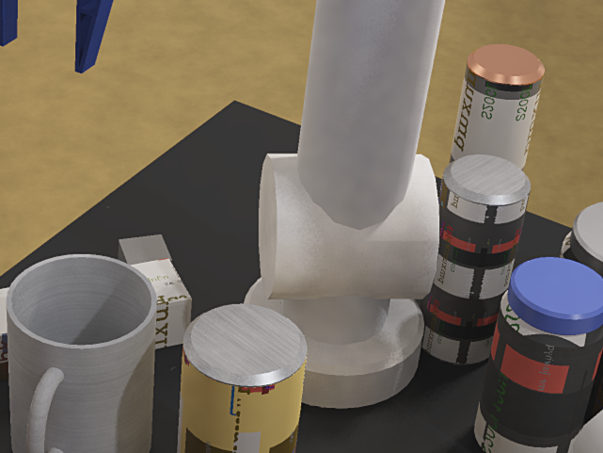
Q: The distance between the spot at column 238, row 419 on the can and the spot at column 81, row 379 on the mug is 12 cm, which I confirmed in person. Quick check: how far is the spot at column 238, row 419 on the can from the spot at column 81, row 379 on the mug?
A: 12 cm.
